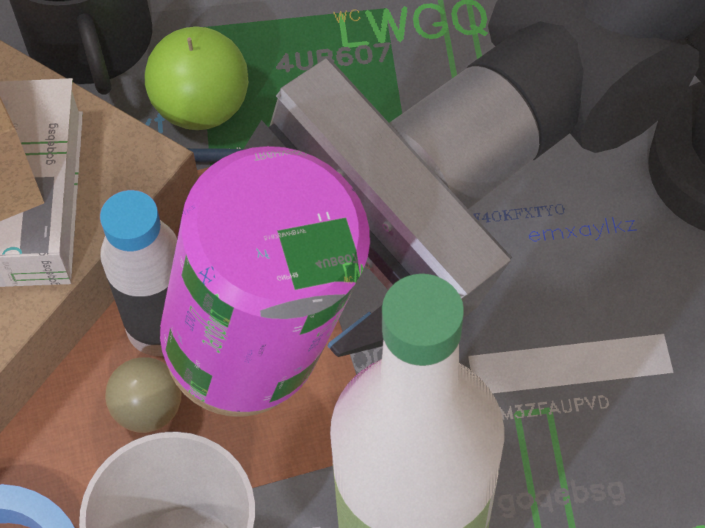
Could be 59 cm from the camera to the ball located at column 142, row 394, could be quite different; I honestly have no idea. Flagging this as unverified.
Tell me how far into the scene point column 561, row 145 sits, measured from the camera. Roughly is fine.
93 cm
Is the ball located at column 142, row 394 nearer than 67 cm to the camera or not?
no
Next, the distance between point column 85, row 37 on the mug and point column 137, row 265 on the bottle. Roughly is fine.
19 cm
